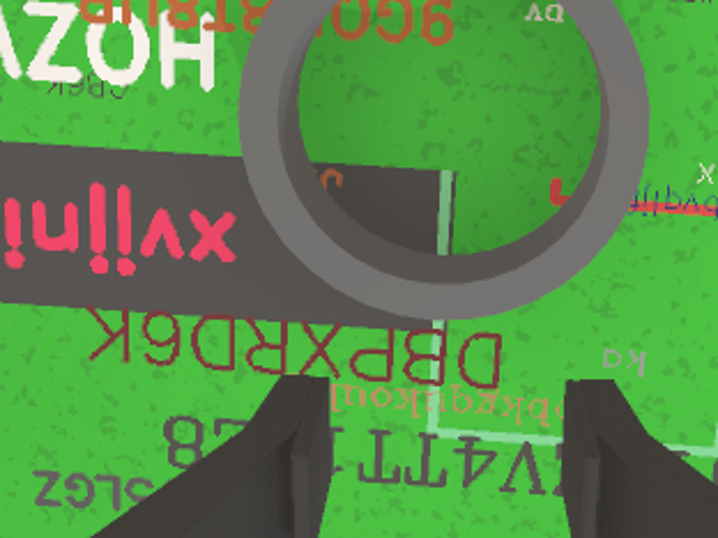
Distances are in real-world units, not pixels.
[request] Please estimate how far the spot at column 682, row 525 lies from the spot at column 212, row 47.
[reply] About 18.4 cm.
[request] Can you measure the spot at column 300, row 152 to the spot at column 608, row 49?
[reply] Around 8.1 cm.
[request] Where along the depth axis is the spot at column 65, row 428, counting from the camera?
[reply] 29.9 cm.
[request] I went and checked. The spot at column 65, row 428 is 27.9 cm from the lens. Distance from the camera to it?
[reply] 27.9 cm, as you mentioned.
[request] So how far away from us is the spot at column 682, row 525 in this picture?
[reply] Depth: 10.6 cm.
